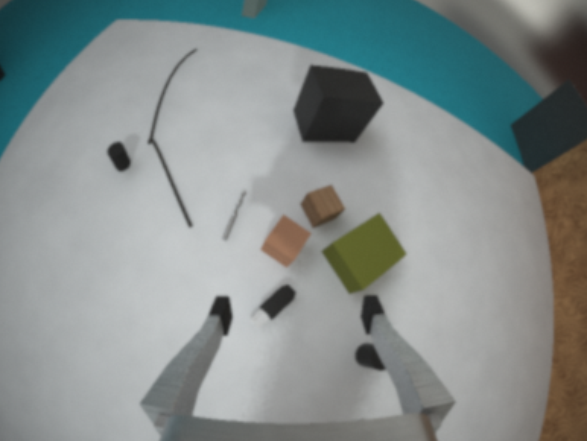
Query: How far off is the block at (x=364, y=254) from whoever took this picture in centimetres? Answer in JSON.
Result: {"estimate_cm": 26}
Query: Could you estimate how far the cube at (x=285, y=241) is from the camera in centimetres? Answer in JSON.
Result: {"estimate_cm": 24.6}
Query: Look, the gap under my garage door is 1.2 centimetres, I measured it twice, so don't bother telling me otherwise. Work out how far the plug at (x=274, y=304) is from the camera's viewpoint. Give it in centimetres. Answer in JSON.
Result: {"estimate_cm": 24.1}
